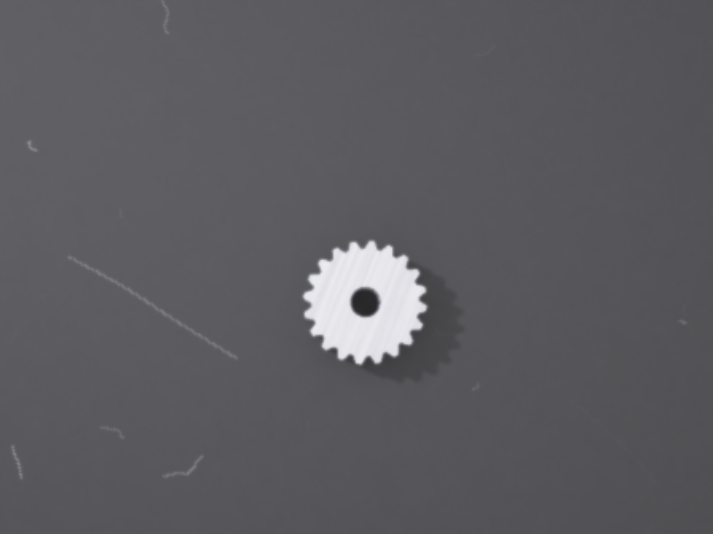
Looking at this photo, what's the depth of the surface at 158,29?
237 millimetres
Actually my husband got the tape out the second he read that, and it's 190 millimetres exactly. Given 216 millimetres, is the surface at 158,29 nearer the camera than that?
Yes
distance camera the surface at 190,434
182 millimetres
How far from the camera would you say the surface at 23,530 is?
180 millimetres
